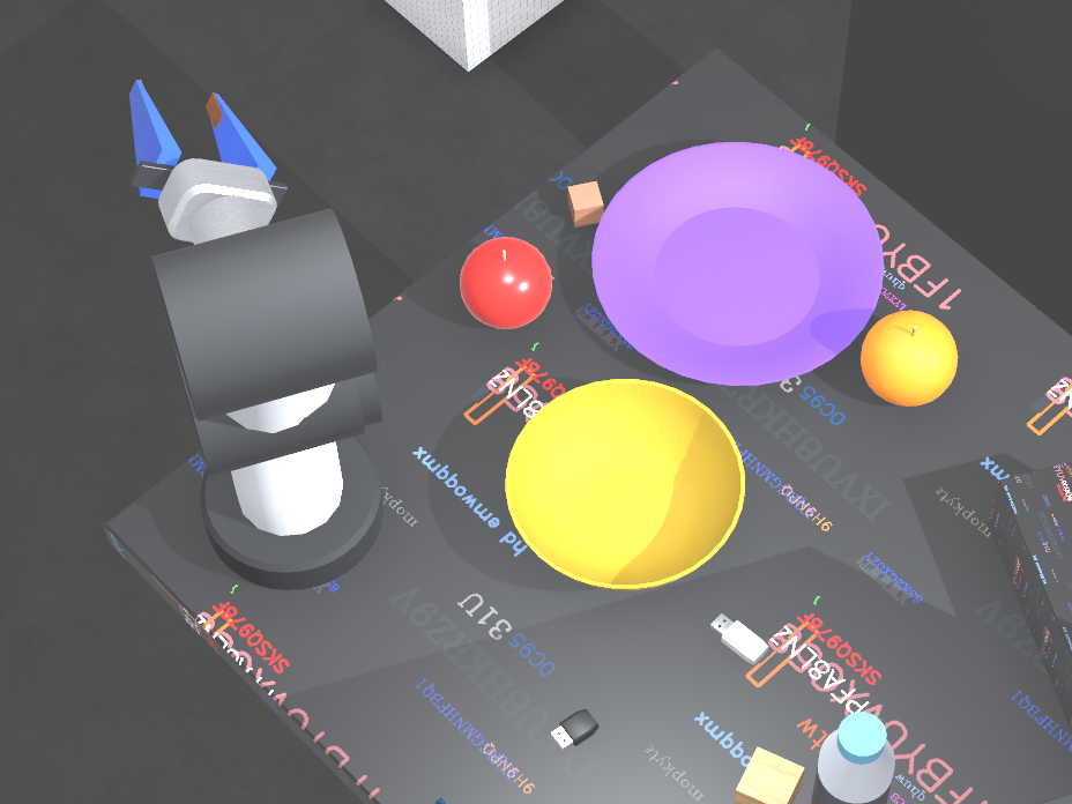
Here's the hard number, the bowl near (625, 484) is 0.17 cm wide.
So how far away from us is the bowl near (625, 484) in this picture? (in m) 1.91 meters
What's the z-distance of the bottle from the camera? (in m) 1.69 meters
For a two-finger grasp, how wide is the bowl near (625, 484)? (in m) About 0.17 meters, going by the photo. Is 0.17 cm a typo?
